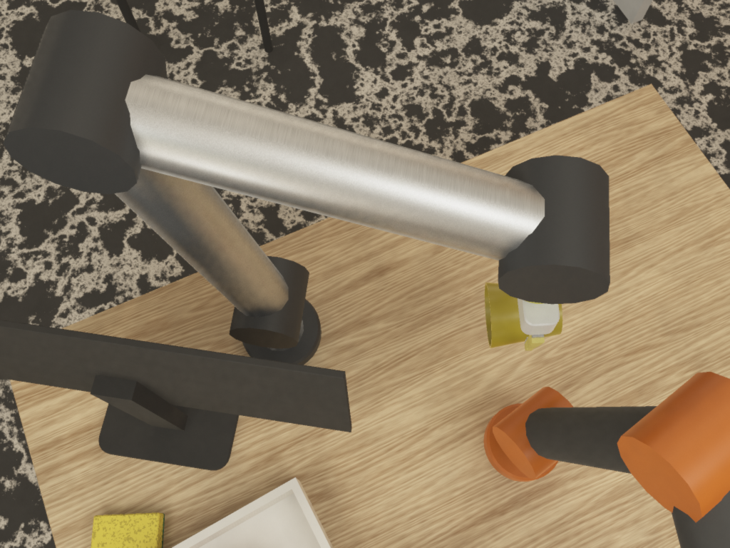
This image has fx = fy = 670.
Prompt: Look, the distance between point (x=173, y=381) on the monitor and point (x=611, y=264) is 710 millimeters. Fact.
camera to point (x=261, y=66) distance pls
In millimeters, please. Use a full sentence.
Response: Point (x=261, y=66) sits 1914 millimeters from the camera.

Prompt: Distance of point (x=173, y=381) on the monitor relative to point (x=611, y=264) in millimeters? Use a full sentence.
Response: A string stretched from point (x=173, y=381) on the monitor to point (x=611, y=264) would measure 710 millimeters.

